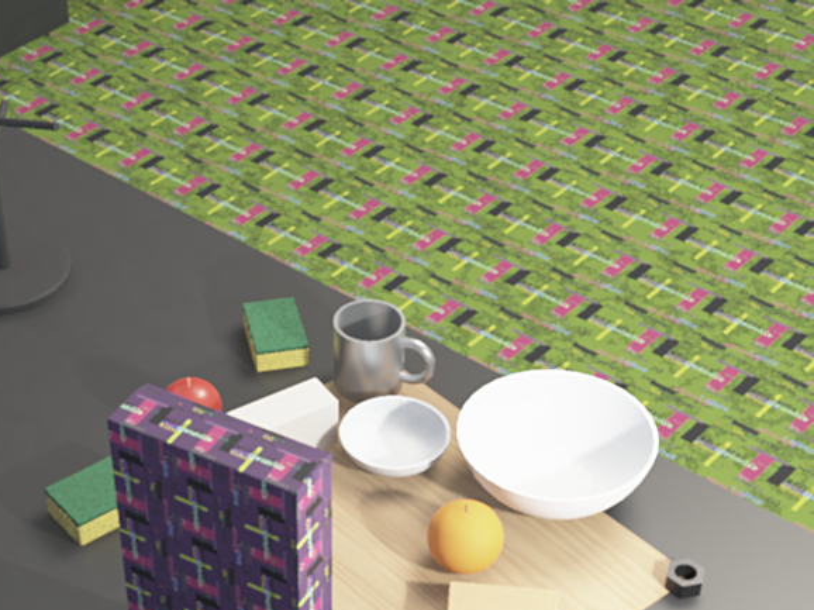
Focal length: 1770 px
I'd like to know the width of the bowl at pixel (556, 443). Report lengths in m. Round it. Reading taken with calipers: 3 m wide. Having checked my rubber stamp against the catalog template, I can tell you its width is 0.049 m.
Roughly 0.2 m. The 3 m figure must have the wrong number or unit.
